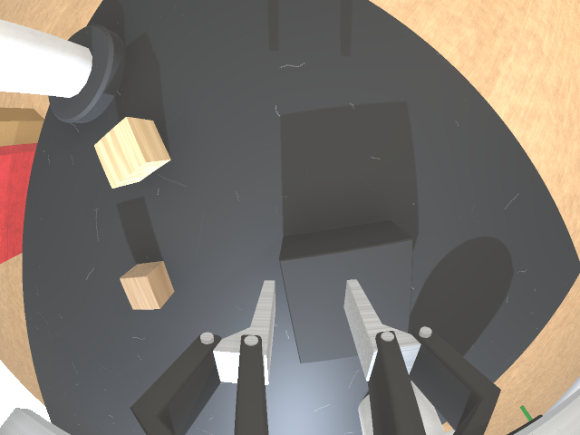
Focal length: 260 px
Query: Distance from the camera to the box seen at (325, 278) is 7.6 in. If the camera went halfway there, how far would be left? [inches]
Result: 3.8 in.
